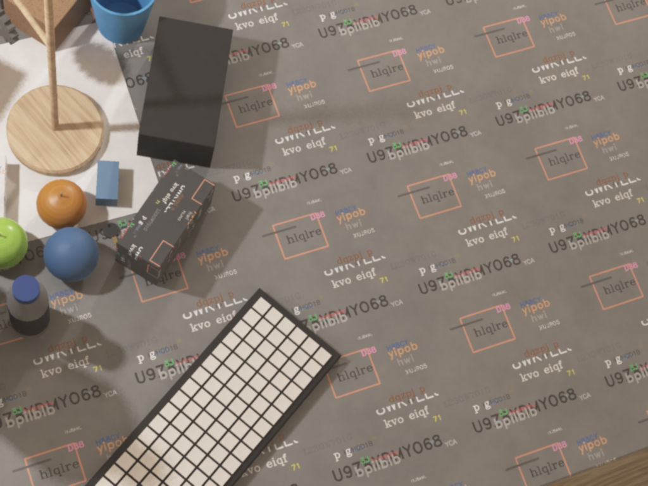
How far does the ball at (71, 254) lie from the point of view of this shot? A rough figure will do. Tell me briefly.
Estimated at 1.6 meters.
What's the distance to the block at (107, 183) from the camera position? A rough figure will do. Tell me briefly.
Approximately 1.7 meters.
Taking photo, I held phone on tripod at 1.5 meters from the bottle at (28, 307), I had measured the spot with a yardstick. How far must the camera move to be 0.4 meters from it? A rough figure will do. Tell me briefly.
Going by the figure you gave, it's 1.1 meters.
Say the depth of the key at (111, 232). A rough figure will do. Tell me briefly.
Depth: 1.7 meters.
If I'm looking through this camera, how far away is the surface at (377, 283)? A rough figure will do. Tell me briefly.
1.7 meters.
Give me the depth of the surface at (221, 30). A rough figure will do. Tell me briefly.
The depth is 1.7 meters.
